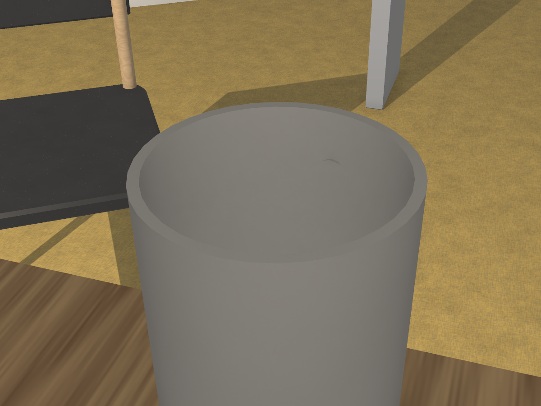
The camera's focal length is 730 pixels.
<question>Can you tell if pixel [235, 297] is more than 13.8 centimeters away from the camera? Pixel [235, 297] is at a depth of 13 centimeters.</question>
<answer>No.</answer>
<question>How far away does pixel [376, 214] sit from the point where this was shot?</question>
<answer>~17.3 centimeters.</answer>
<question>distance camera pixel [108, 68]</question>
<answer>~225.6 centimeters.</answer>
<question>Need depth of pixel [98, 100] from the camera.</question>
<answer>~121 centimeters.</answer>
